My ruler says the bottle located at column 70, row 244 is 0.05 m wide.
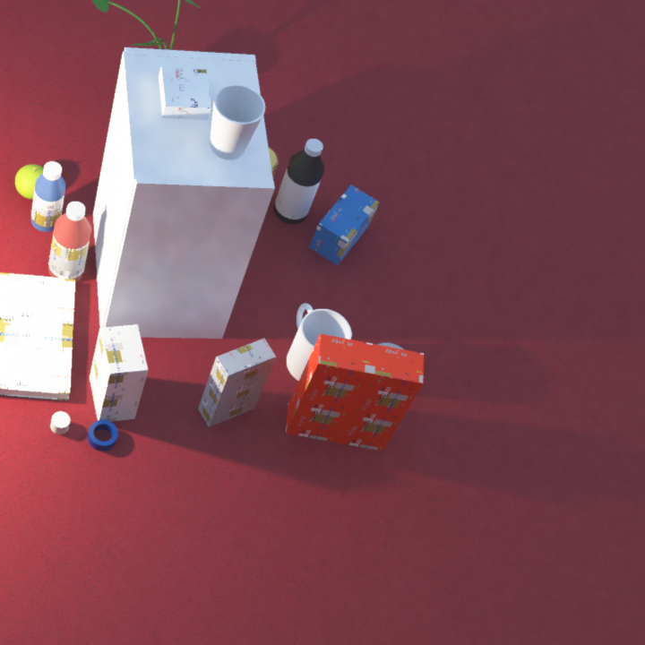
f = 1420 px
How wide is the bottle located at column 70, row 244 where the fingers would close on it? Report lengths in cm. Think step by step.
Physical size ≈ 5.0 cm (from the question)
So the width is 5.0 cm.
